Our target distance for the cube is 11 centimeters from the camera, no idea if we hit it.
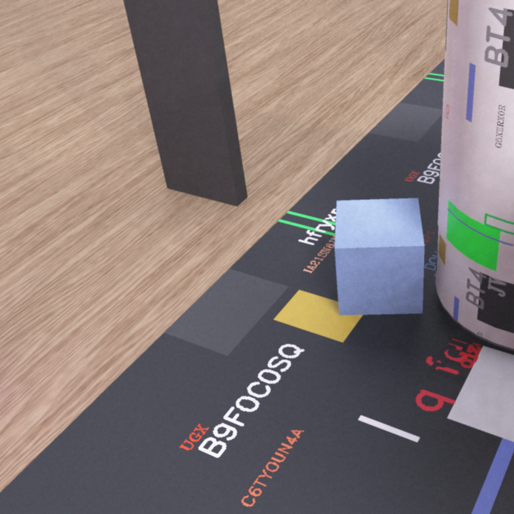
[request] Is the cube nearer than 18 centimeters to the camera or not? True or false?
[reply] False.
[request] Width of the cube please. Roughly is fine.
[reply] Roughly 3 centimeters.
